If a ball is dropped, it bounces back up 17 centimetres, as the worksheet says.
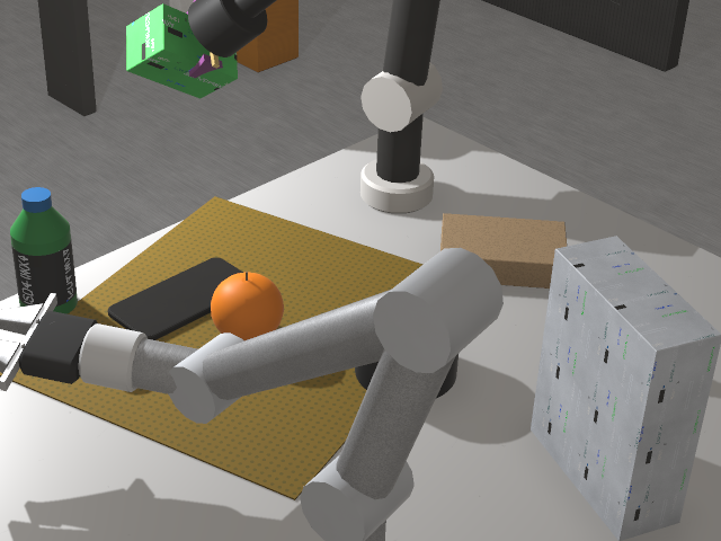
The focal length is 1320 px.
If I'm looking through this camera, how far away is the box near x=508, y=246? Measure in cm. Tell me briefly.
151.3 centimetres, roughly.
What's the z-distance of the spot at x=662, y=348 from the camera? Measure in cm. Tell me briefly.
About 106.3 centimetres.
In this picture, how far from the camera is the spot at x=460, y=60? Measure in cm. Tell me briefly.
I'd say 355.4 centimetres.
